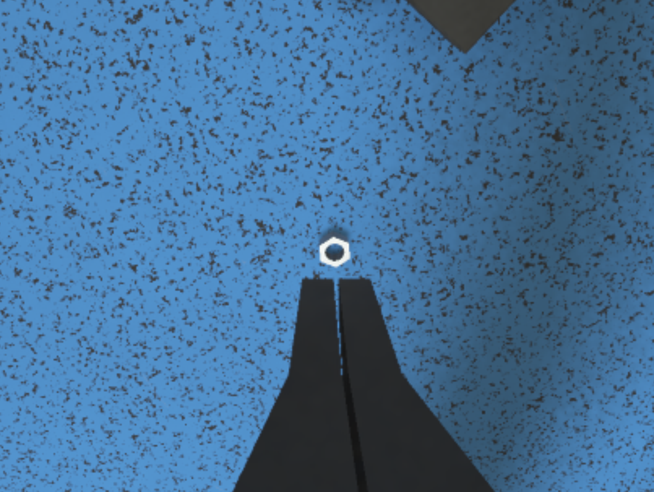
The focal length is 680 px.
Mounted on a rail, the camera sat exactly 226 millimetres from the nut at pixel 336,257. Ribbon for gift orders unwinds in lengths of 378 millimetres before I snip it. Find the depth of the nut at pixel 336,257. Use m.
0.226 meters.
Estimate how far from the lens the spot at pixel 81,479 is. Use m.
0.267 meters.
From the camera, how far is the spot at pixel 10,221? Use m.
0.218 meters.
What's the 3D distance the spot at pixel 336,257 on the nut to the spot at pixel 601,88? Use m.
0.098 meters.
